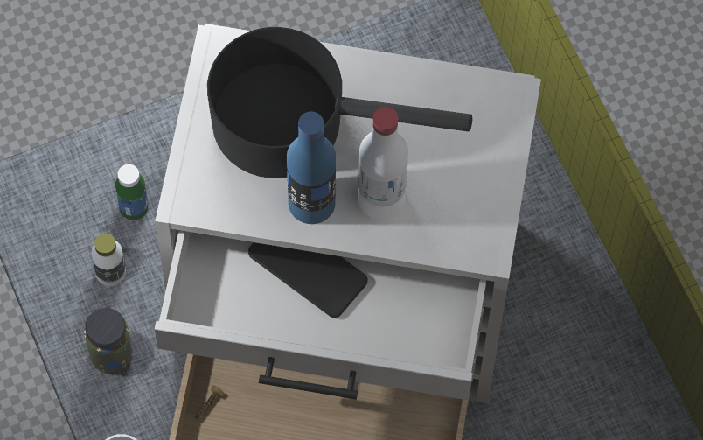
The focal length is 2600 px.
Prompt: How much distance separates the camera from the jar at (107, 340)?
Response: about 3.6 m

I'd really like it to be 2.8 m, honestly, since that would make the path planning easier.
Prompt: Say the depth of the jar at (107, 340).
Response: about 3.6 m

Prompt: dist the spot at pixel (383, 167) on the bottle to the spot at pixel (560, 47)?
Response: about 0.56 m

